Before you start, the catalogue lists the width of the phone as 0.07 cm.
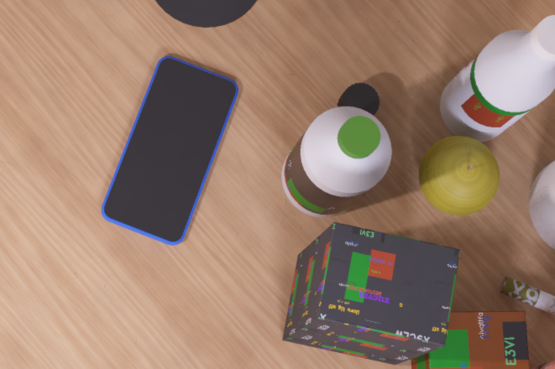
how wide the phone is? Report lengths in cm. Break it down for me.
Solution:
0.07 cm can't be right, so I'll go by the picture.
Distance ≈ 142.1 cm
Endpoints: (129, 135), (210, 166)
Apparent size = √((210 - 129)² + (166 - 135)²) = 87 px
Focal length ≈ 1720 px
True size = distance × apparent size / focal length = 142.1 × 87 / 1720 = 7.2 cm
